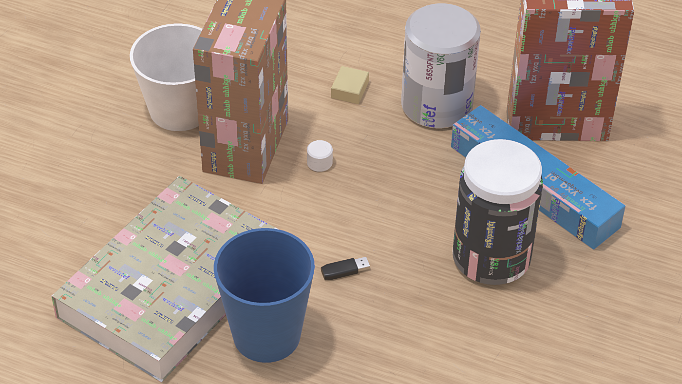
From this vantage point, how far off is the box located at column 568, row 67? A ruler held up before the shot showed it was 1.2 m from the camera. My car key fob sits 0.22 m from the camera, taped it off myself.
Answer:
1.2 m
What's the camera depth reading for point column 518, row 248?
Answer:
1.13 m
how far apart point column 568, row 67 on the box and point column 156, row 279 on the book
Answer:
0.36 m
